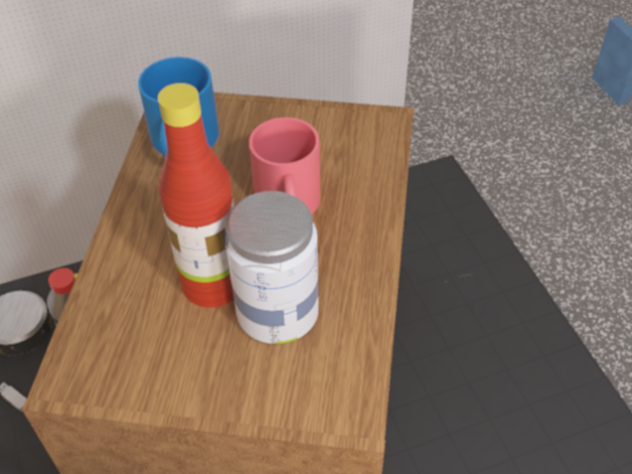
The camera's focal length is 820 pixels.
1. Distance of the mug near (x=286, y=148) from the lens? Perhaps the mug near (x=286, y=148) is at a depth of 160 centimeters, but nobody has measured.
84.3 centimeters.
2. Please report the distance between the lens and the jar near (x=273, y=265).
65.3 centimeters.
